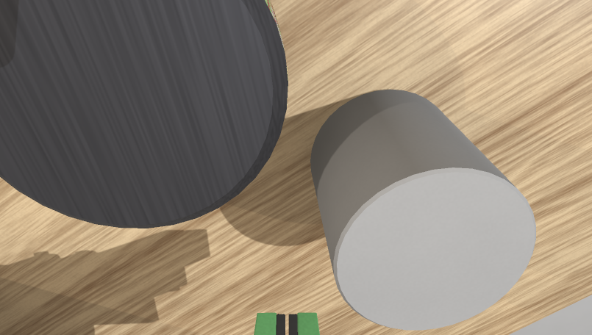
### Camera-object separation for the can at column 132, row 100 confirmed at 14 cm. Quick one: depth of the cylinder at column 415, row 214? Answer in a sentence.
The z-distance from the camera to the cylinder at column 415, row 214 is 14 cm.

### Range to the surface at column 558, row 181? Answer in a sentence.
The distance between the lens and the surface at column 558, row 181 is 22 cm.

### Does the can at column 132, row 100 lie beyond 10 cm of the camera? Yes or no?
Yes.

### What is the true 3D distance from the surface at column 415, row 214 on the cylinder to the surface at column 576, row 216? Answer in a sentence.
As the crow flies, the surface at column 415, row 214 on the cylinder to the surface at column 576, row 216 is 15 cm.

